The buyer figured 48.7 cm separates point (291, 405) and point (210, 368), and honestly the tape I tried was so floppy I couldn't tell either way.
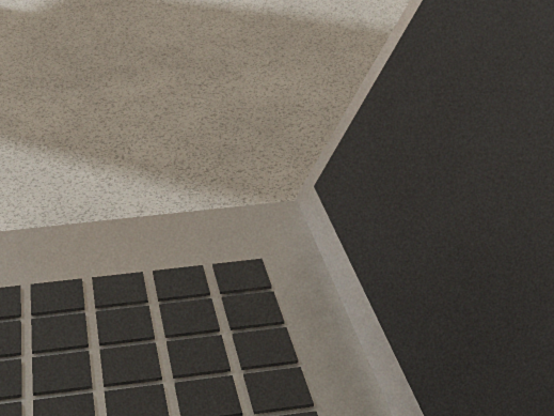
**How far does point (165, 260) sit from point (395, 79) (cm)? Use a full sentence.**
The direct distance between point (395, 79) and point (165, 260) works out to 9.2 cm.

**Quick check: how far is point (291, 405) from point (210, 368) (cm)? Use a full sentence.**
Measured point to point, point (291, 405) and point (210, 368) are 2.7 cm apart.

